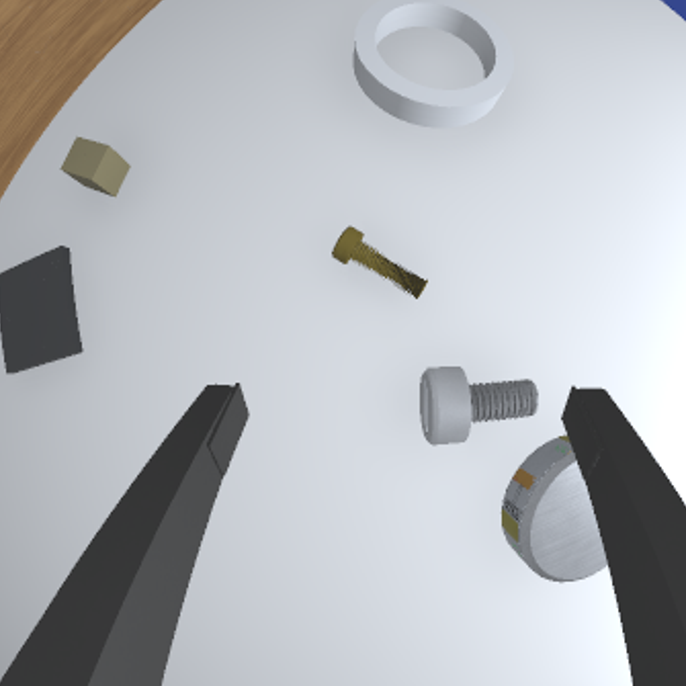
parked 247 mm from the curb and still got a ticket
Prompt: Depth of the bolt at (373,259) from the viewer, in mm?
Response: 199 mm.

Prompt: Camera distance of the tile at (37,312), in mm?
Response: 205 mm.

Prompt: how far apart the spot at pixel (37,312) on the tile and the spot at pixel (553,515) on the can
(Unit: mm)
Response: 312 mm.

